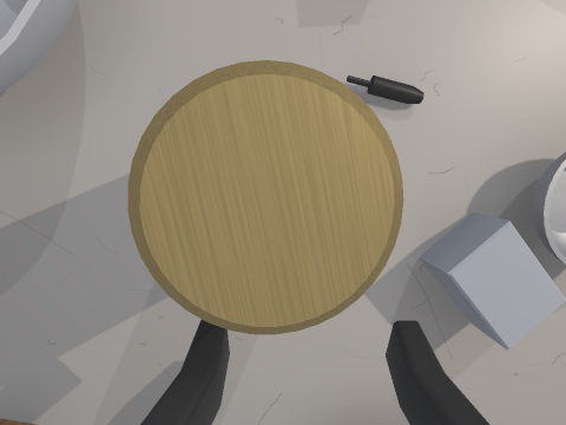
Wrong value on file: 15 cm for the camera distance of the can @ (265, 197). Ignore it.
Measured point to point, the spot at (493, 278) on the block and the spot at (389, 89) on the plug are 12 cm apart.
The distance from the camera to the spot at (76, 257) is 20 cm.
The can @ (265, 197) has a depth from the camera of 8 cm.
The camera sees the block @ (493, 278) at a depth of 18 cm.
